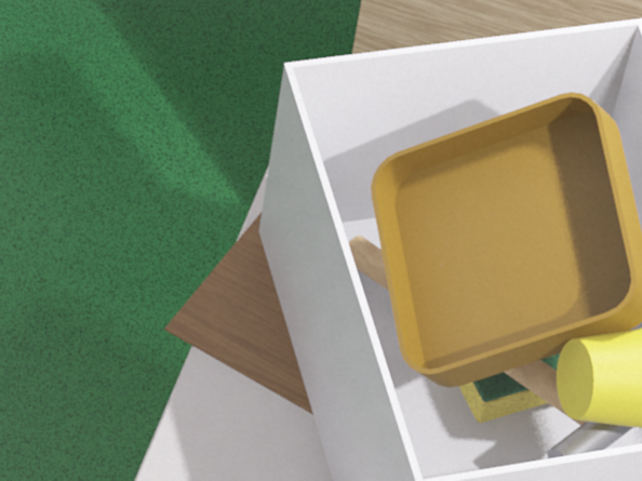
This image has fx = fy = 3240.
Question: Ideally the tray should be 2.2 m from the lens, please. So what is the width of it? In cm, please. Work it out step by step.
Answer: Depth ≈ 252.6 cm
Endpoints: (387, 280), (633, 199)
Apparent span = √((633 − 387)² + (280 − 199)²) = 259 px
Physical span = depth × apparent span ÷ focal length = 252.6 × 259 ÷ 3240 = 20.2 cm
